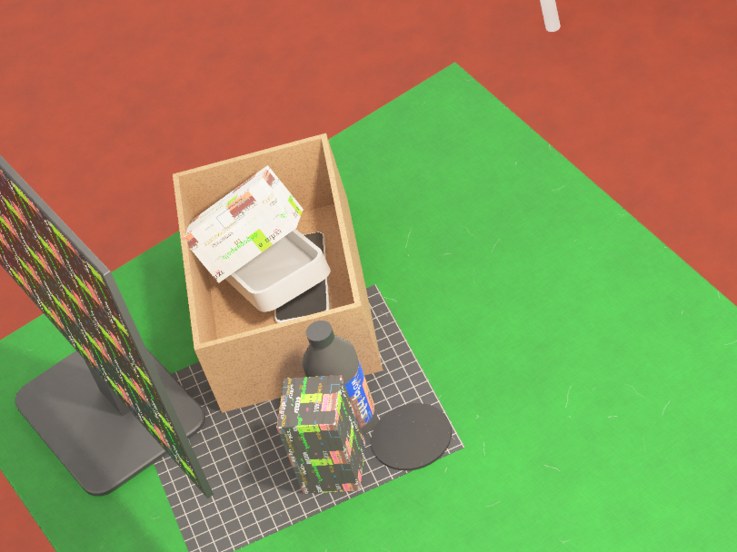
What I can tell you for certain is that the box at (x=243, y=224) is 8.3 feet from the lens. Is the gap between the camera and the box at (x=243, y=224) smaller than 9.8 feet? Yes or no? yes
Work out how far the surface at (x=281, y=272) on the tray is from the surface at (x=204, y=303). A string stretched from the surface at (x=281, y=272) on the tray to the surface at (x=204, y=303) would measure 0.3 feet.
